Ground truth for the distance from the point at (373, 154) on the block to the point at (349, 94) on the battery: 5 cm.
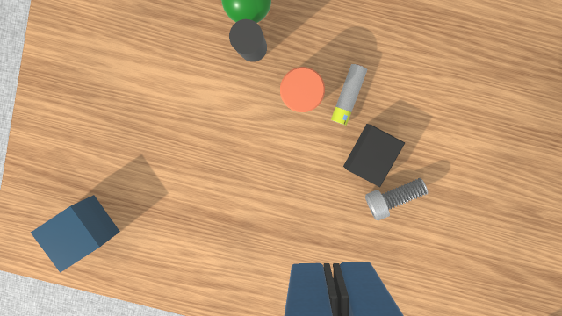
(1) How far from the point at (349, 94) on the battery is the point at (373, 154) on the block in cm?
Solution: 5 cm.
